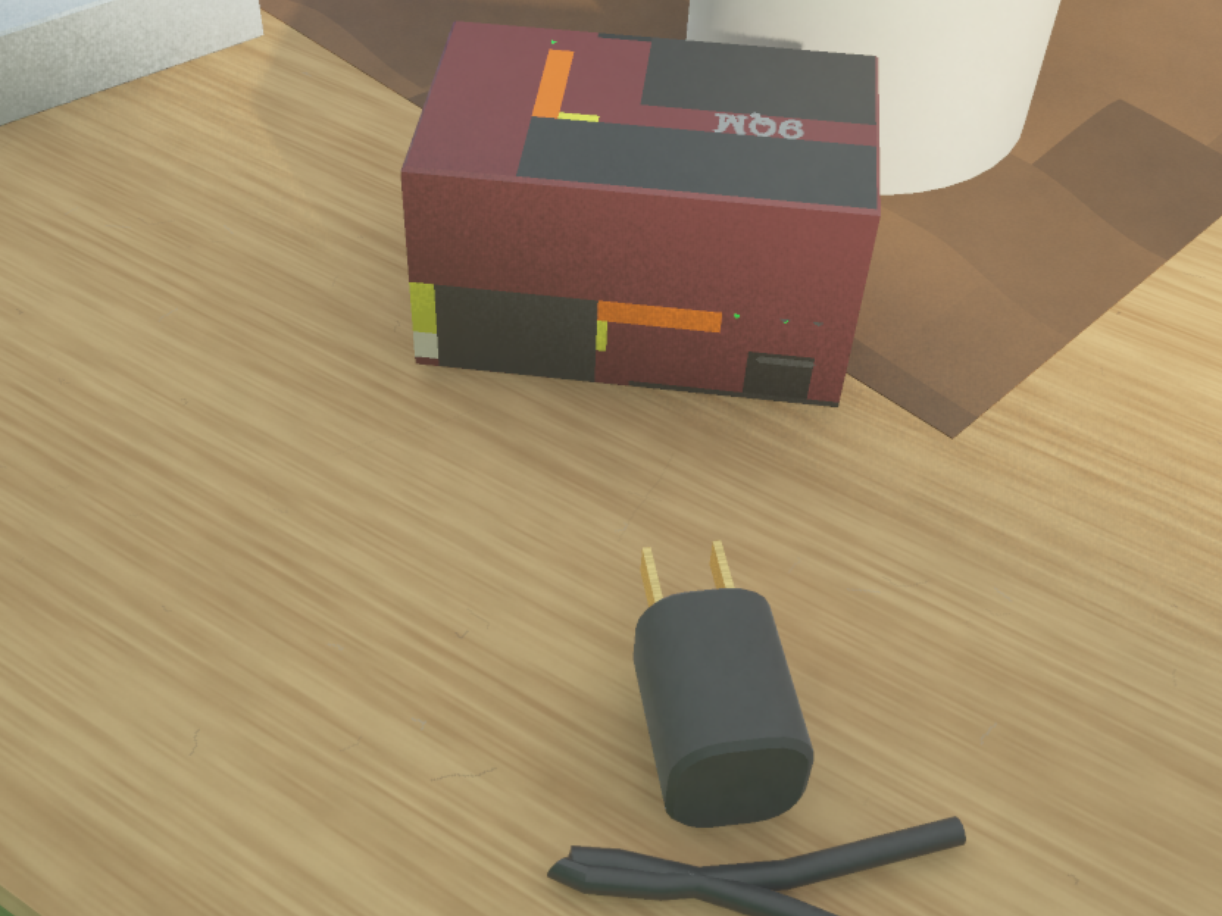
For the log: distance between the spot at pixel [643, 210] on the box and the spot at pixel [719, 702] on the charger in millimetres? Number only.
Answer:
99
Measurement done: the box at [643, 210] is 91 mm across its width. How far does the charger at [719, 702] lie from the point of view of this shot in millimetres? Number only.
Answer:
230
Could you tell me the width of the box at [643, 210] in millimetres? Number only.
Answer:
91
